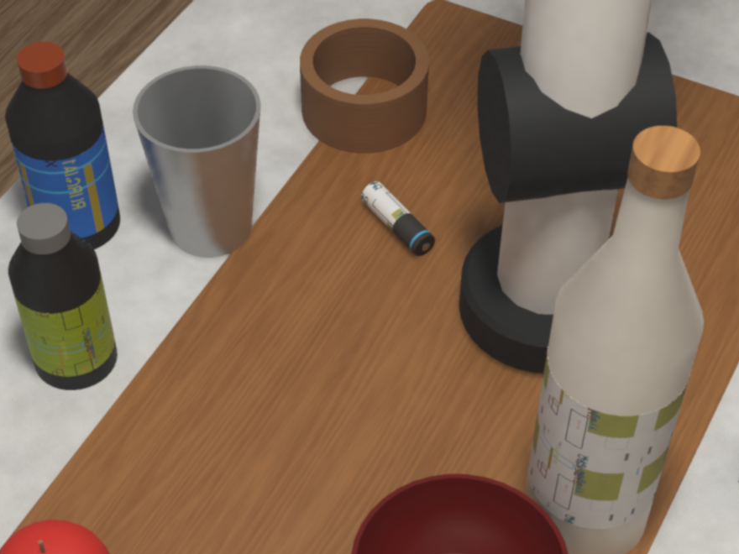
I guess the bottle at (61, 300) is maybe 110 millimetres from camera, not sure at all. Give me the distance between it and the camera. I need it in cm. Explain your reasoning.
Actual size ~ 5.4 cm
Edge pixels: (18, 307), (103, 284)
Size in pixels = sqrt((103 - 18)**2 + (307 - 284)**2) = 88 px
Focal length ~ 1470 px
Depth = focal length * actual size / size in pixels = 1470 * 5.4 / 88 = 90.2 cm
